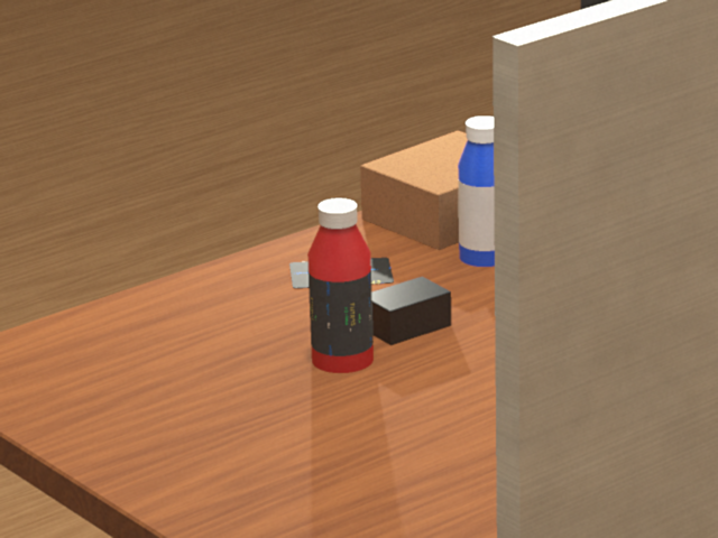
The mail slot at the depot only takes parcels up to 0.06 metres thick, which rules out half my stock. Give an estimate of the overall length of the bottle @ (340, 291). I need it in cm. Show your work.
Distance ≈ 210.9 cm
Edges: (337, 198), (343, 372)
Size in the image = √((343 − 337)² + (372 − 198)²) = 174 px
Focal length ≈ 2690 px
True size = distance × size in the image / focal length = 210.9 × 174 / 2690 = 13.6 cm
